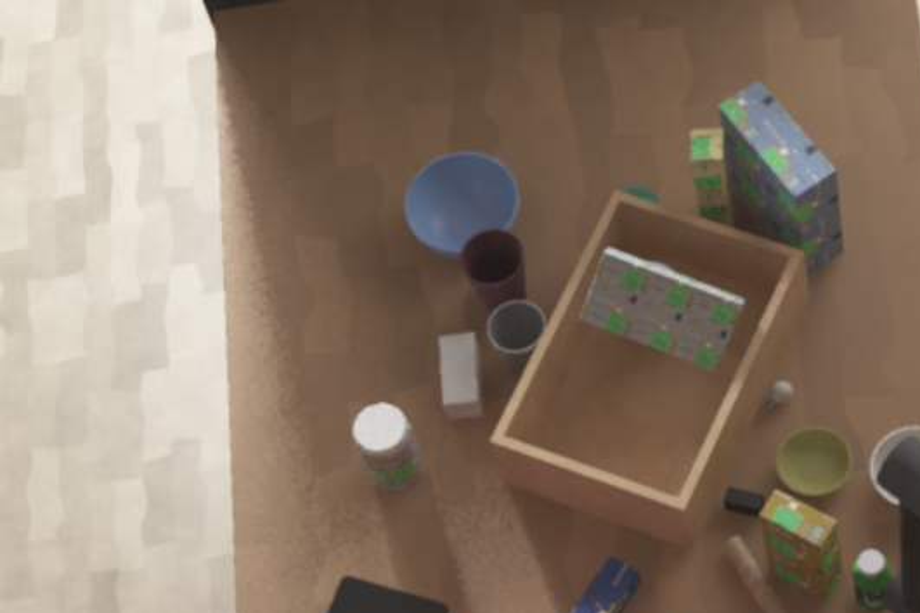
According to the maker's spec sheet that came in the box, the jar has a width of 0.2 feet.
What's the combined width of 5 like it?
Going by the figure you gave, it's 1 foot.
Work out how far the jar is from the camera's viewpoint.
The depth is 10.6 feet.
